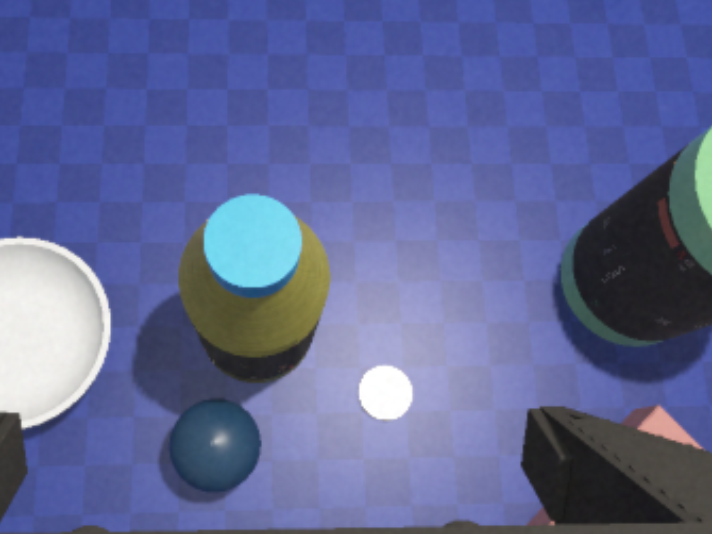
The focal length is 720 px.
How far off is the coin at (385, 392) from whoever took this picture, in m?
0.343
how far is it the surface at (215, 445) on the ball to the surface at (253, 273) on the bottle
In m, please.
0.107
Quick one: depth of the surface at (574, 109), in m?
0.401
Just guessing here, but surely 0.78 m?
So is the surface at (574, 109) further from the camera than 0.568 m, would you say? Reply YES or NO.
NO
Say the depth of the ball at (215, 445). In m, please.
0.29
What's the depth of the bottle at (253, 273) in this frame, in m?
0.216
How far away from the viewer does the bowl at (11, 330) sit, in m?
0.327
